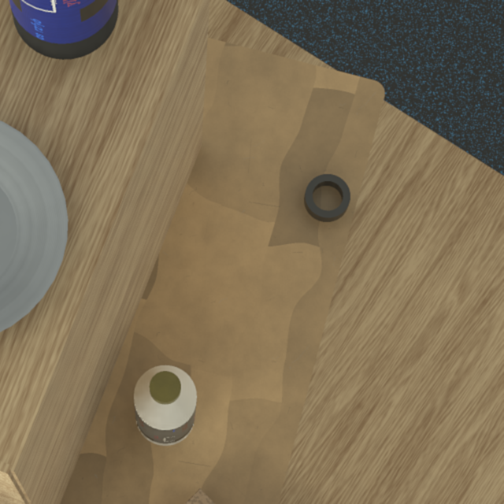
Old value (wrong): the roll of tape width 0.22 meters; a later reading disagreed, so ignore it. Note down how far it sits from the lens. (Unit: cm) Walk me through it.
Physical size ≈ 4.8 cm
Opposite edges: (304, 198), (350, 198)
Size in pixels = 350 − 304 = 46 px
Focal length ≈ 2070 px
Depth = focal length × physical size ÷ size in pixels = 2070 × 4.8 ÷ 46 = 216.0 cm
